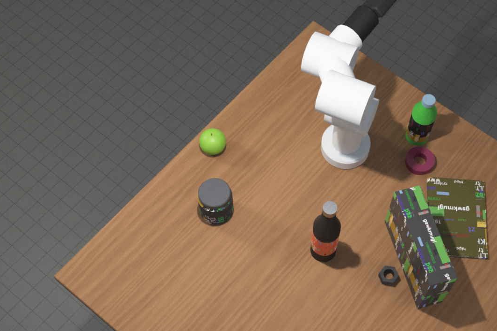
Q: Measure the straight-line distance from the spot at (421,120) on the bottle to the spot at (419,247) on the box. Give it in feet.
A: That's roughly 1.1 ft.
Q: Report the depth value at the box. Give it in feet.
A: The camera is 5.3 ft from the box.
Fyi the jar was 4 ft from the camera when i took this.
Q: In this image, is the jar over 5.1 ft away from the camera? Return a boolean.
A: False
